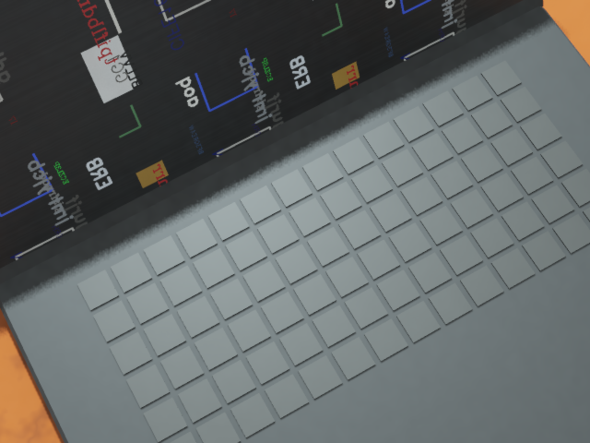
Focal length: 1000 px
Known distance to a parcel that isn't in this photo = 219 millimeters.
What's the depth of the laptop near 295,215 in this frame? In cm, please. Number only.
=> 52.6
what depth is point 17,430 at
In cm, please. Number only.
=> 49.8
